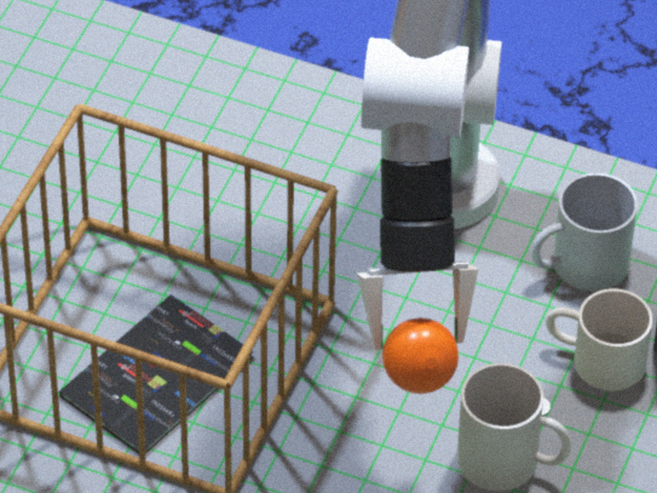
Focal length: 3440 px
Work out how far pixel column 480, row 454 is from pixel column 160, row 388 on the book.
1.2 feet
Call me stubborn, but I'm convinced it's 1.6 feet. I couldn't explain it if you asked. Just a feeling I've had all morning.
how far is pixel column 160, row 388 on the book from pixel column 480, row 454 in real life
1.2 feet
